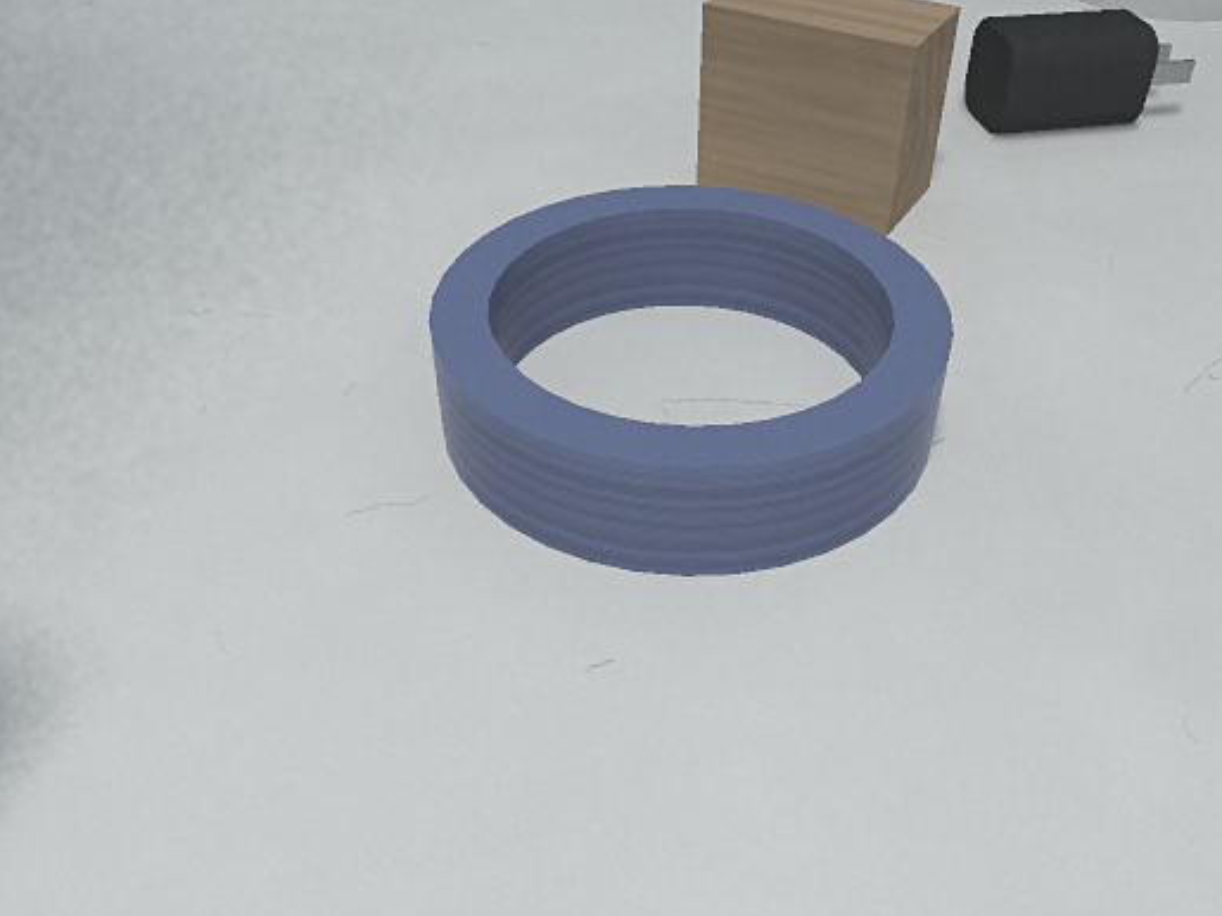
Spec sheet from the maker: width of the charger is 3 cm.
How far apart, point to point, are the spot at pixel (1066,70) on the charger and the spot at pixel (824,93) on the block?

The spot at pixel (1066,70) on the charger and the spot at pixel (824,93) on the block are 9 cm apart.

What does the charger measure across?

The width of the charger is 3 cm.

